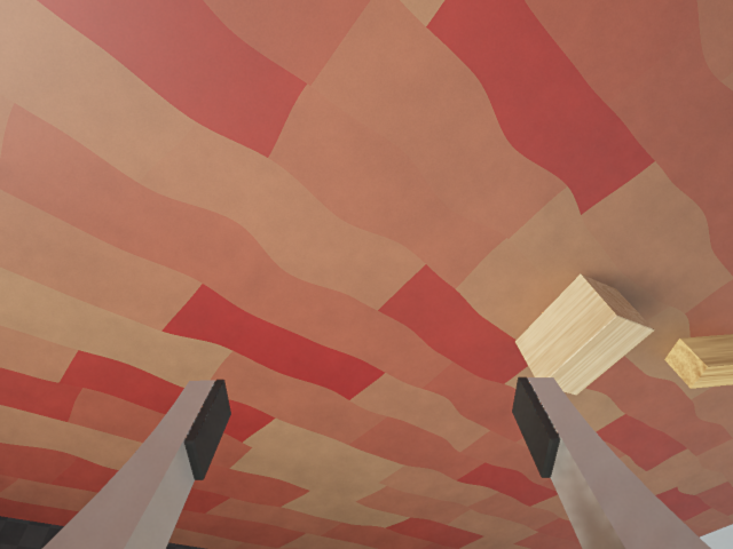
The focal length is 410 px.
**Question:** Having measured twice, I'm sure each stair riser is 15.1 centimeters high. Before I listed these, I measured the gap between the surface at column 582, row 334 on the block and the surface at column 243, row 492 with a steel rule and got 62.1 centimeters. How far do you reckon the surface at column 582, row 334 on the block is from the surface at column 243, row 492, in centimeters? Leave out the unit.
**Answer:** 62.1

